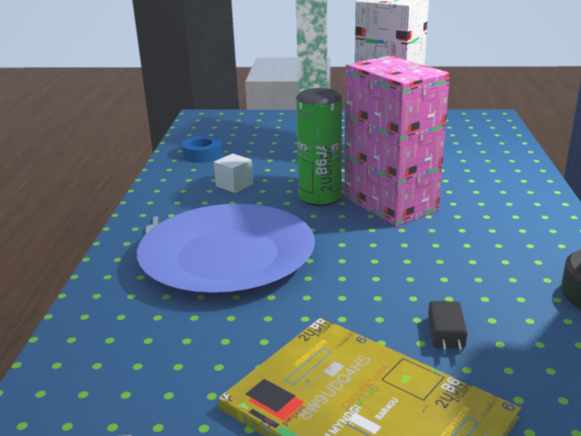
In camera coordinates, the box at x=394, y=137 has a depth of 28.1in.
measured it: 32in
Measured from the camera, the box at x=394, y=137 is 32in away.
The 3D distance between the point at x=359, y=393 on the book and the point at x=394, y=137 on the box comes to 13.9in.
